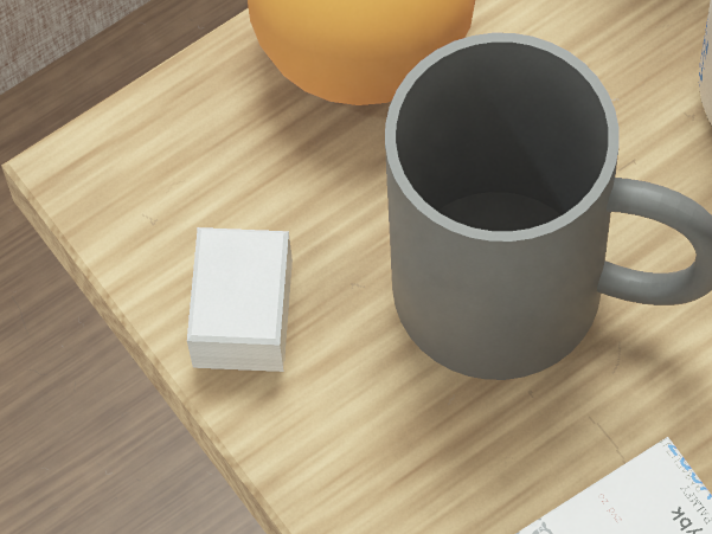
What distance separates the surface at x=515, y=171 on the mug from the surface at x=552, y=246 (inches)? 3.6
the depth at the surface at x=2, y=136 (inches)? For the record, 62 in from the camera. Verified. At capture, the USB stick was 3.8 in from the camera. 62
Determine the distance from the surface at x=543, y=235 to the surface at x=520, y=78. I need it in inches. 2.5
